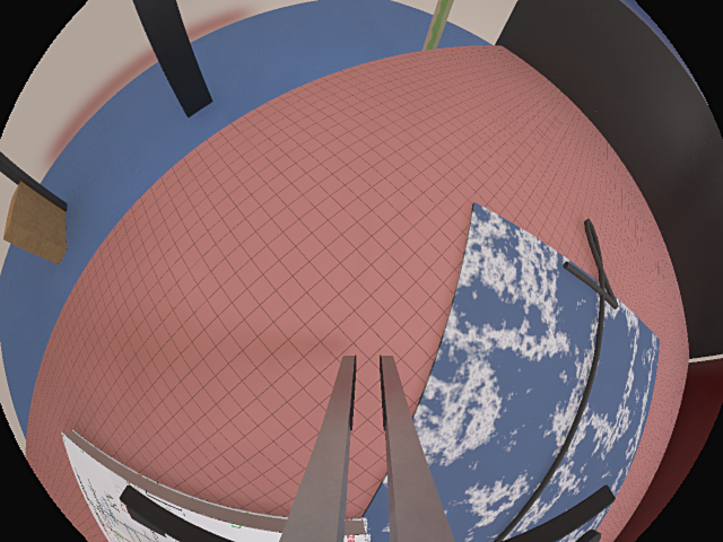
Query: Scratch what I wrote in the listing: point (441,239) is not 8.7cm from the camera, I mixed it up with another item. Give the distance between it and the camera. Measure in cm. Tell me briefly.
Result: Roughly 12.2 cm.
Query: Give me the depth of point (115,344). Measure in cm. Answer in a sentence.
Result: The depth is 8.6 cm.
